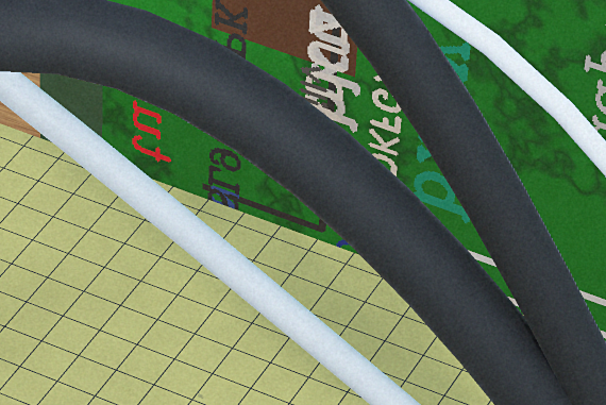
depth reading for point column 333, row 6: 0.456 m
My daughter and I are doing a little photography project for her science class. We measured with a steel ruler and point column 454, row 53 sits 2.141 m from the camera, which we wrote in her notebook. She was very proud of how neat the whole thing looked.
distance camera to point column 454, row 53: 2.141 m
